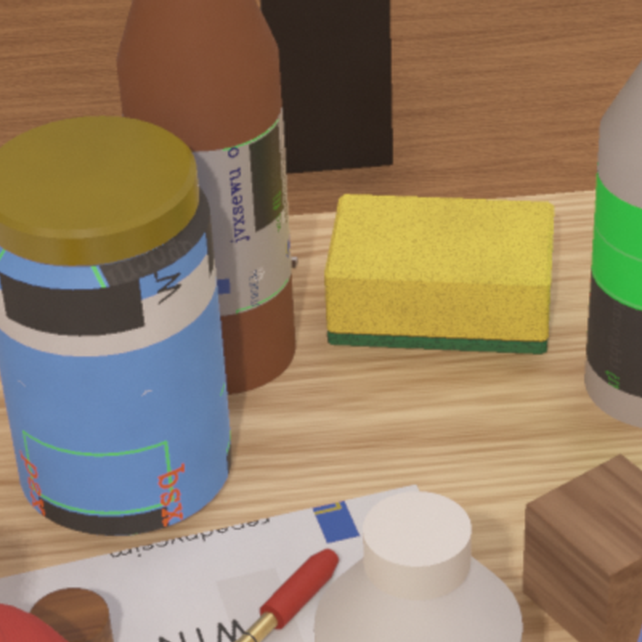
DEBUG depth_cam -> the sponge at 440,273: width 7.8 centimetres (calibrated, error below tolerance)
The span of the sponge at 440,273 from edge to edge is 7.8 centimetres.
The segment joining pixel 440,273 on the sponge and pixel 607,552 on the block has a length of 15 centimetres.
